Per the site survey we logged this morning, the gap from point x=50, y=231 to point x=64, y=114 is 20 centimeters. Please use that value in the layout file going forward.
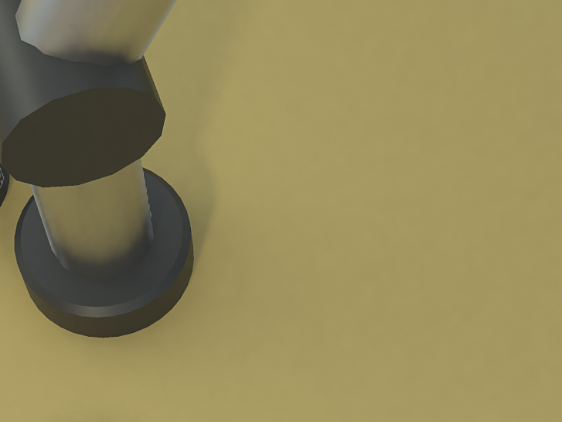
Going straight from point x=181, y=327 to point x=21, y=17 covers 33 centimeters.
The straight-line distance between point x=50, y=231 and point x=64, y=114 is 20 centimeters.
